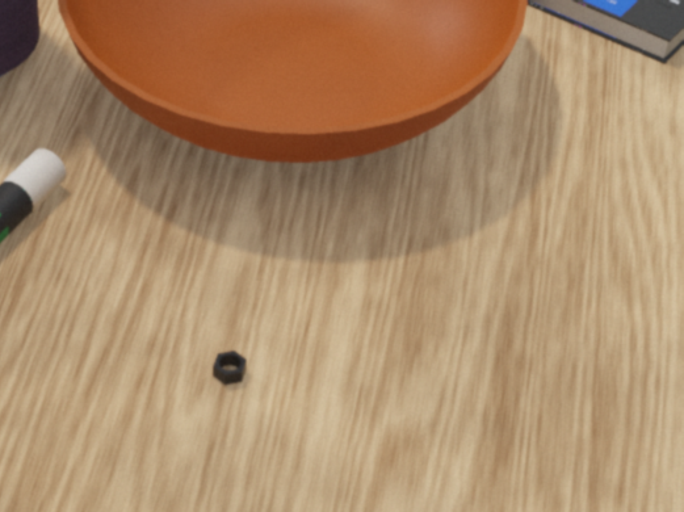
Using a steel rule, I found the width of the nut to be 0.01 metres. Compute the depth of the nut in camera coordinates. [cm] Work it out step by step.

Physical span ~ 1.0 cm (from the question)
Edges: (213, 367), (246, 367)
Span in pixels = 246 - 213 = 33 px
Focal length ~ 1920 px
Distance from the camera = focal length * physical span / span in pixels = 1920 * 1.0 / 33 = 58.2 cm
